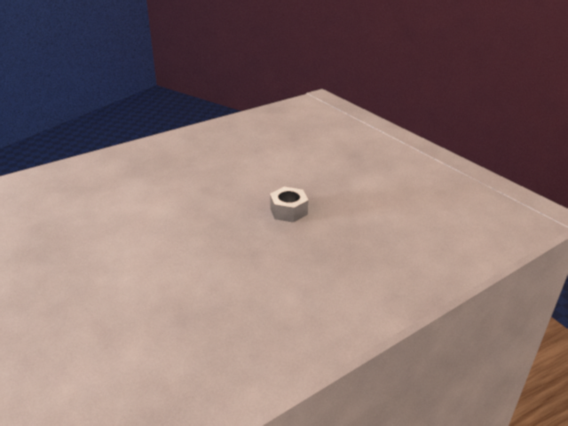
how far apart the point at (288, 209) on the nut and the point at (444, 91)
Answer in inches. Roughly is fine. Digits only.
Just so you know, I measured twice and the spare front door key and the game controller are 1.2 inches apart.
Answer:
103
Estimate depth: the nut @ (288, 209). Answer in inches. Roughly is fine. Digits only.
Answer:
12
